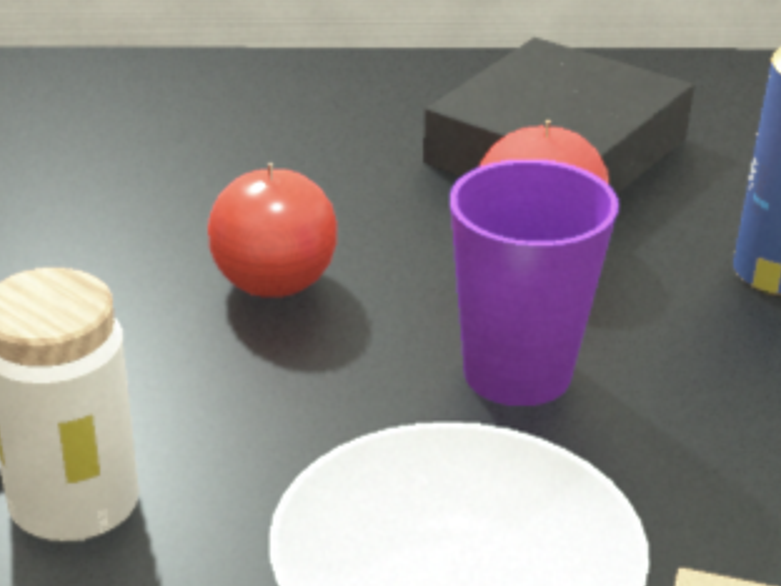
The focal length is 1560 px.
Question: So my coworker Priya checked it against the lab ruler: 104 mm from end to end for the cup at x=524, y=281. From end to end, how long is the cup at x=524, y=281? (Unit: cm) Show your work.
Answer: Real size = 10.4 cm, as given
There's nothing to calculate: the length is 10.4 cm.
